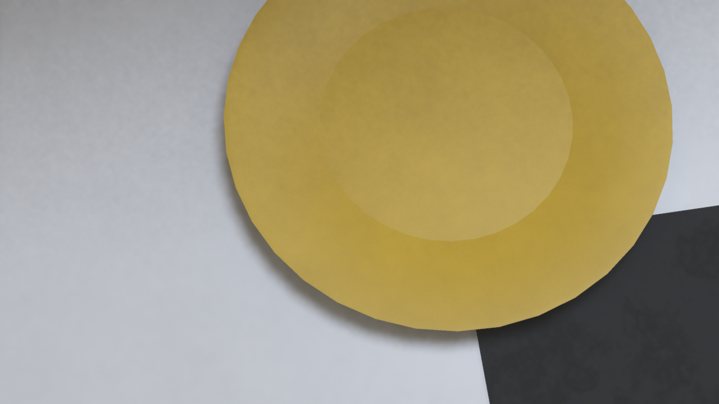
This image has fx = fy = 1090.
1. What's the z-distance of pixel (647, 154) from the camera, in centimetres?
60.1
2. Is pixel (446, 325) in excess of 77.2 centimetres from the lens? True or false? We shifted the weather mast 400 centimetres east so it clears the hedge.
false
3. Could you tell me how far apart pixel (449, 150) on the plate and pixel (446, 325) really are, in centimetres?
10.5
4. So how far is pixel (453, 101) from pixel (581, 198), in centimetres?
9.2
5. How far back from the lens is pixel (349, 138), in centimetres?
61.8
